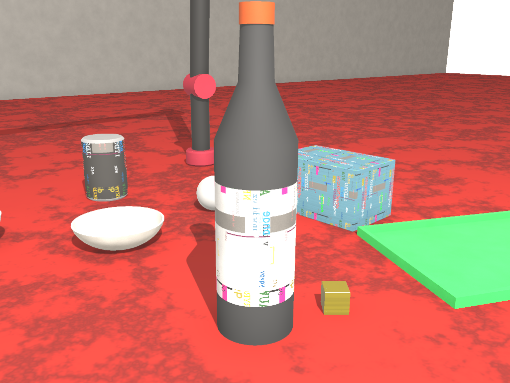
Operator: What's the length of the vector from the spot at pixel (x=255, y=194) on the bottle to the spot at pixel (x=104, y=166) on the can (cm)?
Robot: 51.2
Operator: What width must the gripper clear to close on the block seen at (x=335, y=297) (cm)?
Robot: 2.9
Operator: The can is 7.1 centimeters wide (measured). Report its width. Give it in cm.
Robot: 7.1
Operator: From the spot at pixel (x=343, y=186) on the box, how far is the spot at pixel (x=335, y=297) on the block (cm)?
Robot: 26.1
